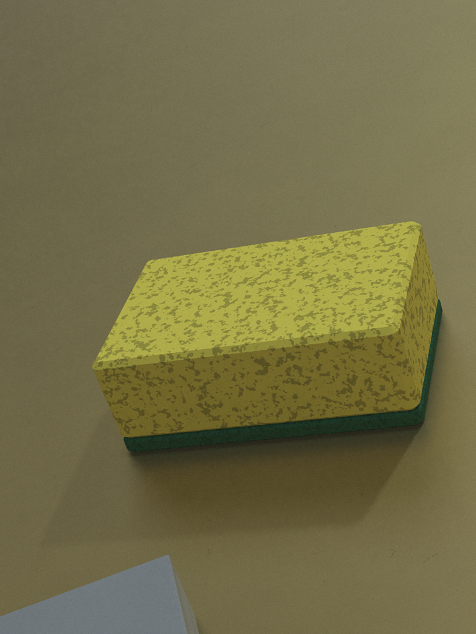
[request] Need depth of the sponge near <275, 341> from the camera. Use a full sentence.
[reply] Along the camera's viewing axis, the sponge near <275, 341> is 432 mm out.
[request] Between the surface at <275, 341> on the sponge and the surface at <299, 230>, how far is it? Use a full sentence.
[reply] The 3D distance between the surface at <275, 341> on the sponge and the surface at <299, 230> comes to 160 mm.
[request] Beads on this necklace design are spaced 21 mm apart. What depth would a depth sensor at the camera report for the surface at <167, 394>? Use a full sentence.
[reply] The depth of the surface at <167, 394> is 453 mm.
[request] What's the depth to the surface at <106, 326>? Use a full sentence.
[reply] The camera is separated from the surface at <106, 326> by 561 mm.
